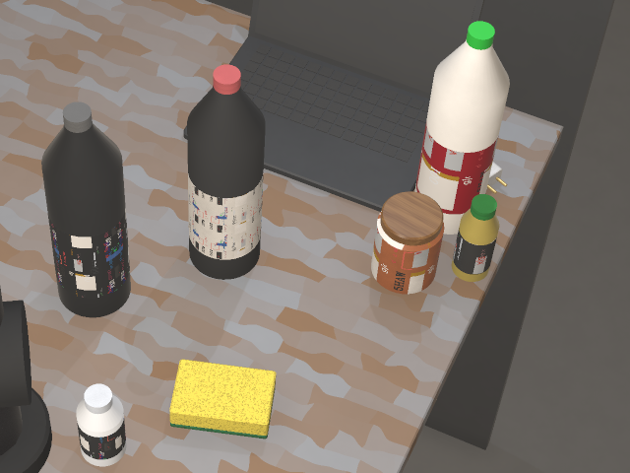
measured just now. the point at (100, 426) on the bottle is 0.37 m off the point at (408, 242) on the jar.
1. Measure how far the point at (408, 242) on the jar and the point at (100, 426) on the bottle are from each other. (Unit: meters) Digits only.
0.37
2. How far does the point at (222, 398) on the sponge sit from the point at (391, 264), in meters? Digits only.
0.23
